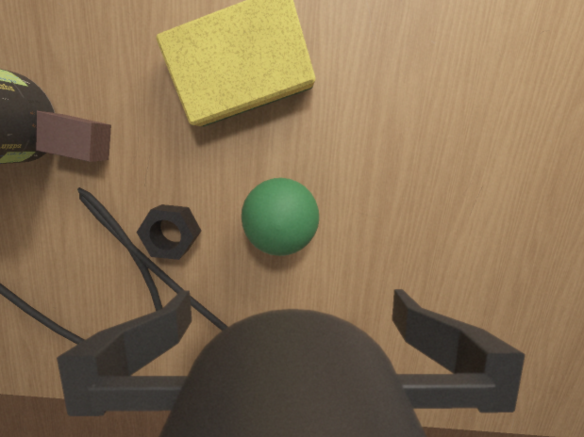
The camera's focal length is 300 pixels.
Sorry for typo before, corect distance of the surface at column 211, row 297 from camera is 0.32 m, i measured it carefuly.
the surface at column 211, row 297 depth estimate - 0.32 m
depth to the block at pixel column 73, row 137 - 0.254 m
